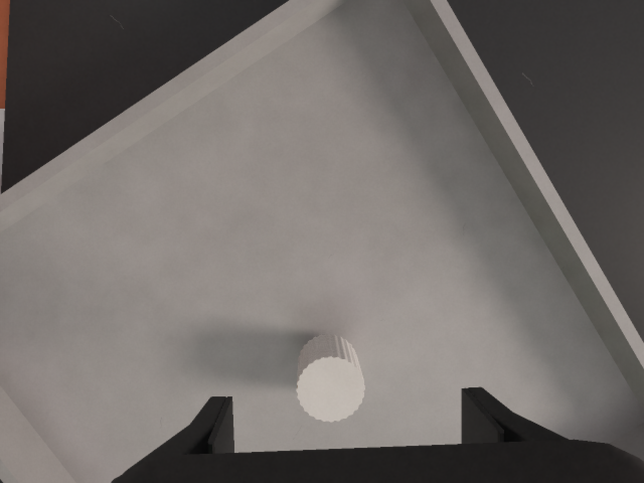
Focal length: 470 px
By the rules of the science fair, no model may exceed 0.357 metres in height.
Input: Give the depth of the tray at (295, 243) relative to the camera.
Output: 0.222 metres or so.
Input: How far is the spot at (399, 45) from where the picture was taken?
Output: Depth: 0.213 metres.
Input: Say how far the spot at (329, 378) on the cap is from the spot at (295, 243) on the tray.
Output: approx 0.064 metres
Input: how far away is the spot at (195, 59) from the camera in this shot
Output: Depth: 0.214 metres.
